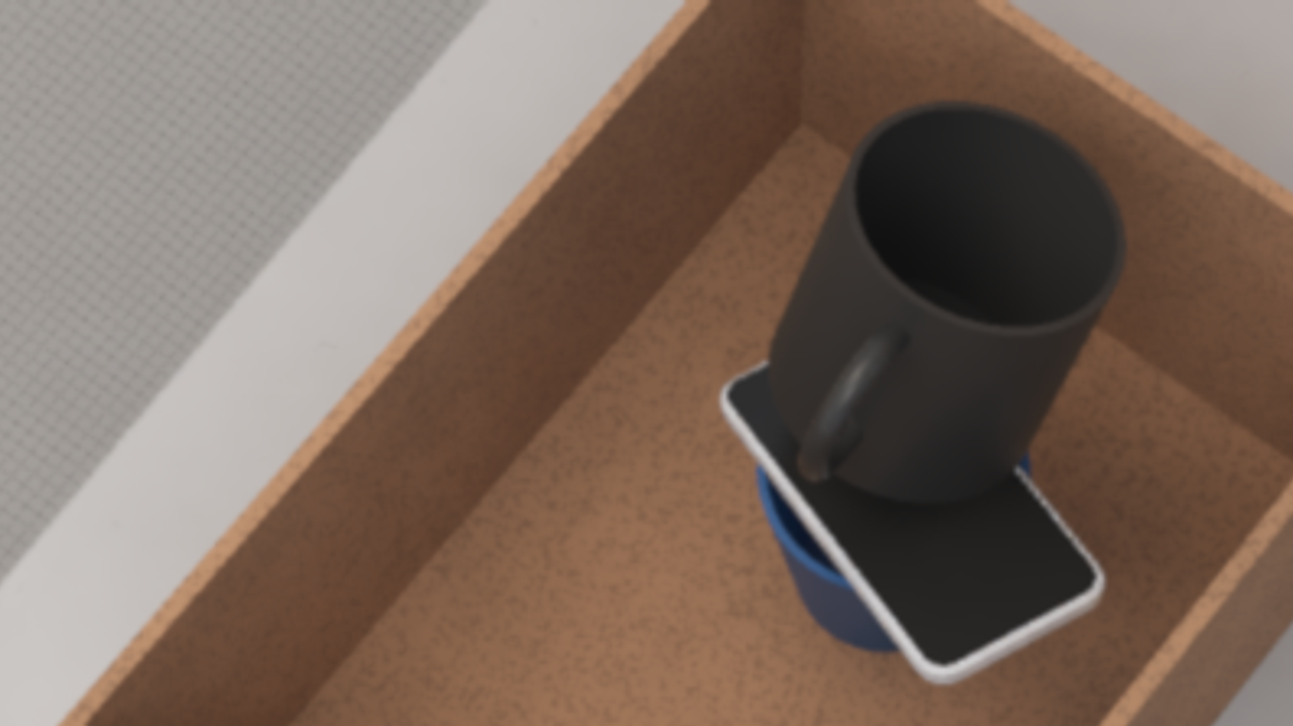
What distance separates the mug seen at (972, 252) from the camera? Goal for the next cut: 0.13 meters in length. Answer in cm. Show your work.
Physical size: about 12.6 cm
Edges: (867, 486), (1028, 120)
Apparent size = sqrt((1028 - 867)^2 + (486 - 120)^2) = 400 px
Focal length: about 4380 px
Depth = focal length * physical size / apparent size = 4380 * 12.6 / 400 = 138.0 cm
